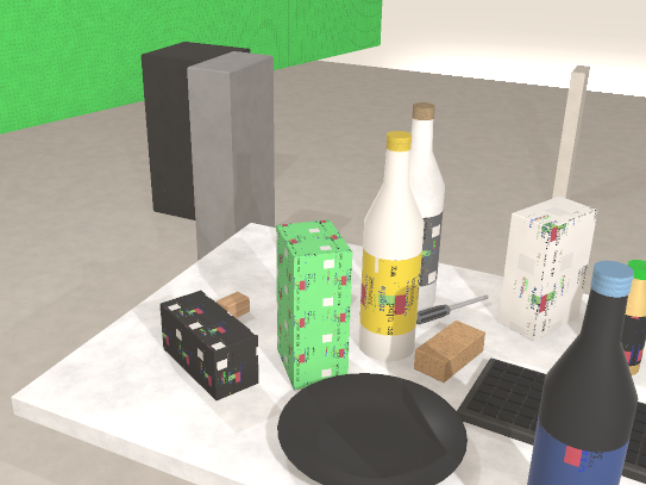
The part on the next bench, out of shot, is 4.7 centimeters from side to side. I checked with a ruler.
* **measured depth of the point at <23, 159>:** 368 centimeters.
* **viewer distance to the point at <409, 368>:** 101 centimeters.
